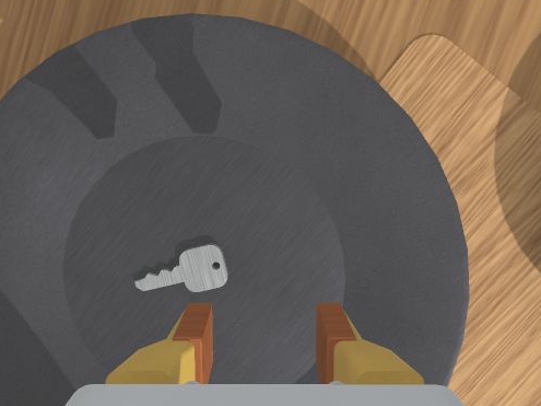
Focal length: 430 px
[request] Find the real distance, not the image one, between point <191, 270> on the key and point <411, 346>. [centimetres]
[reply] It comes to 11.3 centimetres.
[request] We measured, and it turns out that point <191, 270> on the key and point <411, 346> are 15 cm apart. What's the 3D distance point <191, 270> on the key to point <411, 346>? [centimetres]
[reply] Using the given value, 15 centimetres.
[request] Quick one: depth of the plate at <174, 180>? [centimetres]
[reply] 28.8 centimetres.
